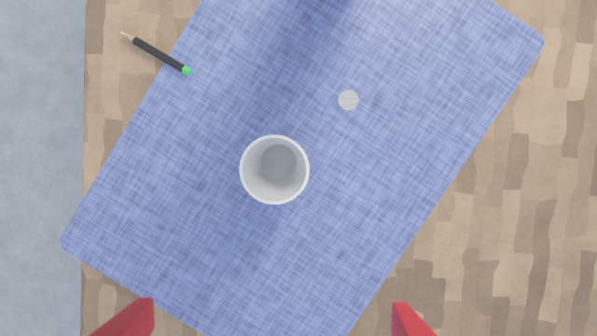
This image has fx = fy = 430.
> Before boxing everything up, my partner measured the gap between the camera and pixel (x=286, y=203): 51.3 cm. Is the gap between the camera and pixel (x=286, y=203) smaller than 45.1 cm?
no
